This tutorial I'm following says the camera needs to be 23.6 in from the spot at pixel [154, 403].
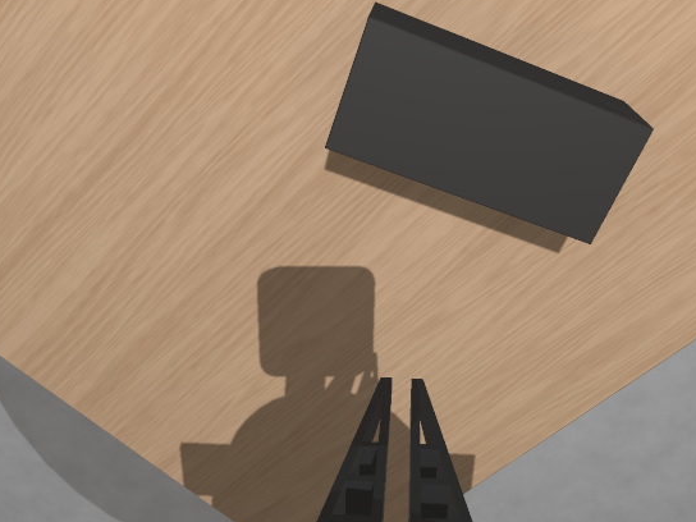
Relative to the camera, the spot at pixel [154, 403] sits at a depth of 14.4 in.
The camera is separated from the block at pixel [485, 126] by 9.7 in.
